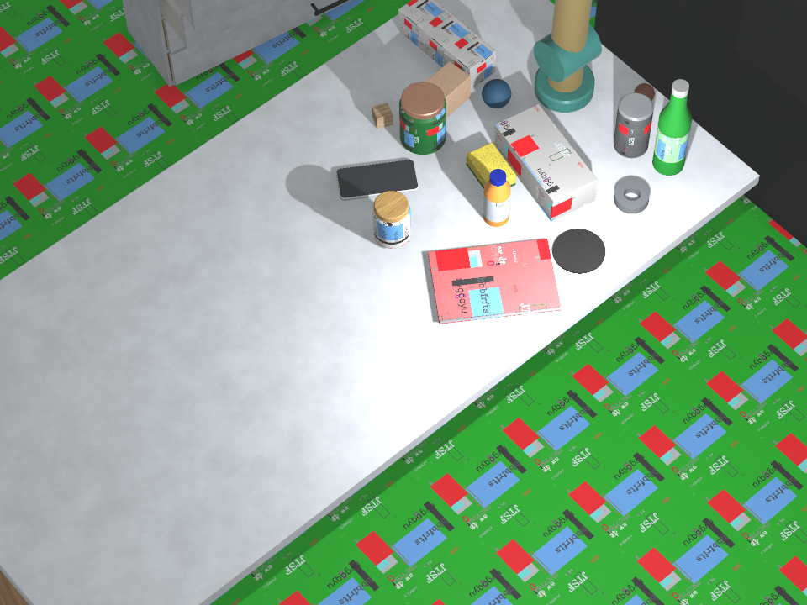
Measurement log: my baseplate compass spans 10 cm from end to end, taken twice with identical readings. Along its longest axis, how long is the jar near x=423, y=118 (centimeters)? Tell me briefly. Along its longest axis, the jar near x=423, y=118 measures 14 cm.
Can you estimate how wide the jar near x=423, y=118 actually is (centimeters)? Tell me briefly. In reality, the jar near x=423, y=118 is 9 cm wide.
